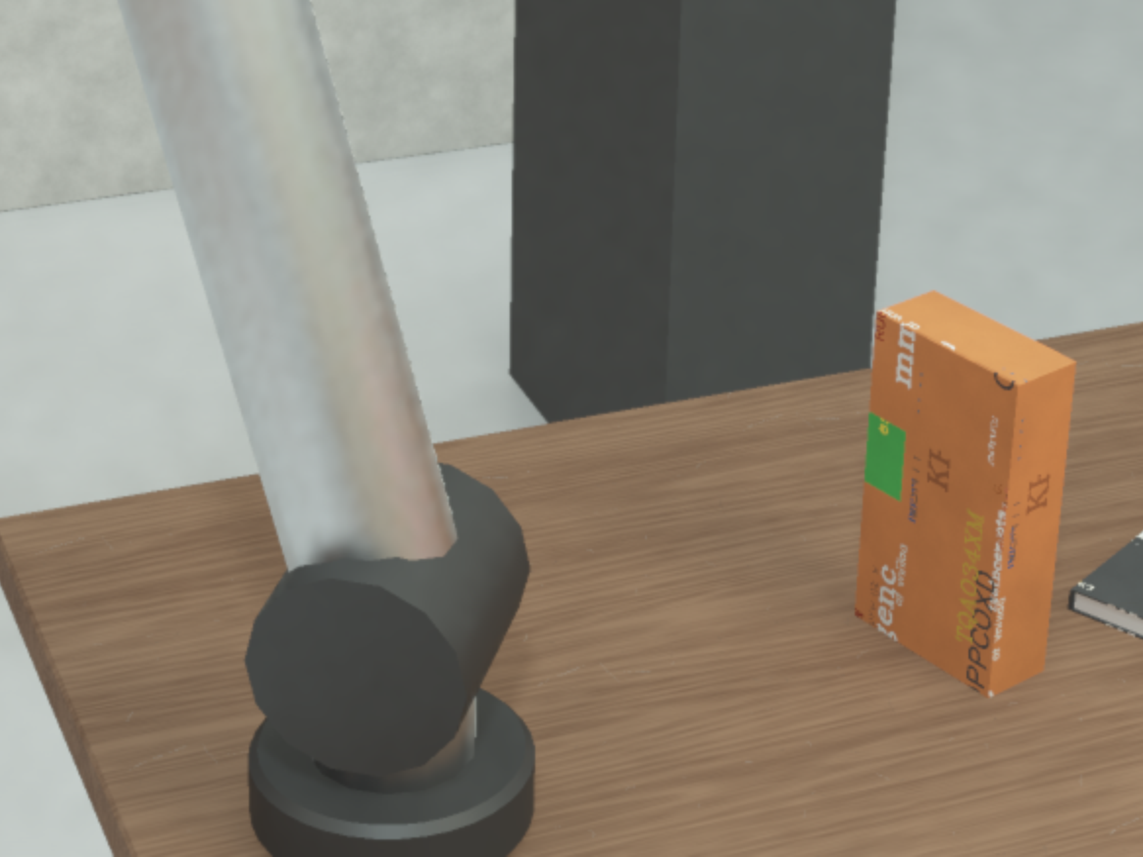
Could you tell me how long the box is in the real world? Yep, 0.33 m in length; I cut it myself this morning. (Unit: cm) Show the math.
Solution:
True span: about 33.0 cm (your figure)
So the length is 33.0 cm.
